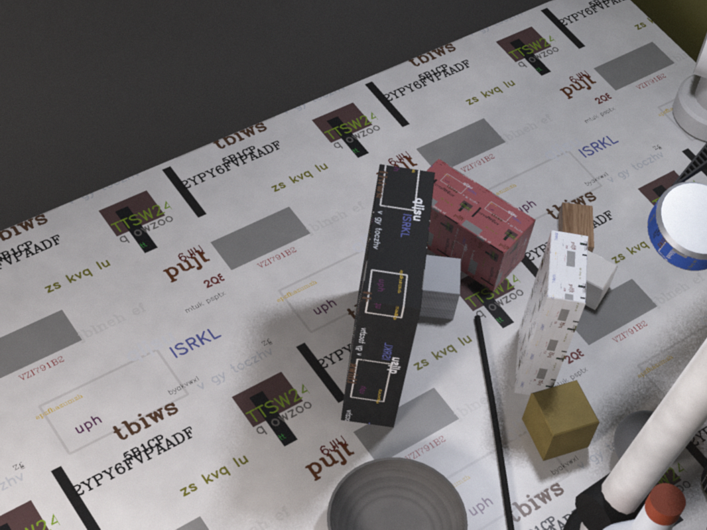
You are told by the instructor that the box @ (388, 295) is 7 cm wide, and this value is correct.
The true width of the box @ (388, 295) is 7 cm.
